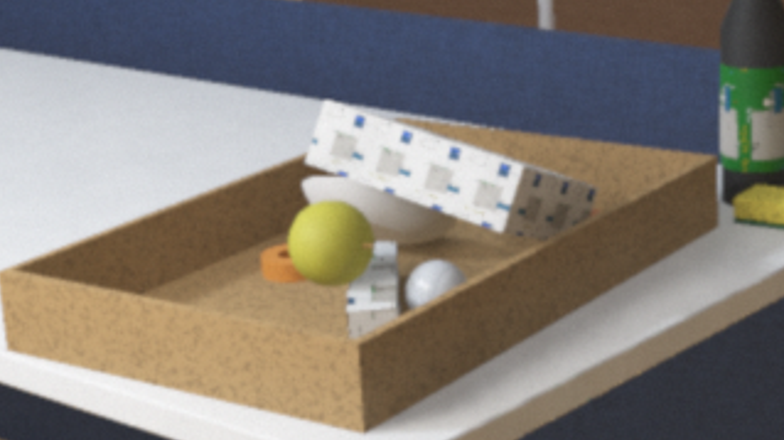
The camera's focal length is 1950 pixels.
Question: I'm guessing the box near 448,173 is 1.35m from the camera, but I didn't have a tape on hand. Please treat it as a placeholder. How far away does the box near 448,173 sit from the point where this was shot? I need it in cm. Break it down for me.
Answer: Physical size ≈ 26.0 cm
Edge pixels: (314, 131), (583, 221)
Apparent size = √((583 - 314)² + (221 - 131)²) = 284 px
Distance = focal length × physical size / apparent size = 1950 × 26.0 / 284 = 178.5 cm
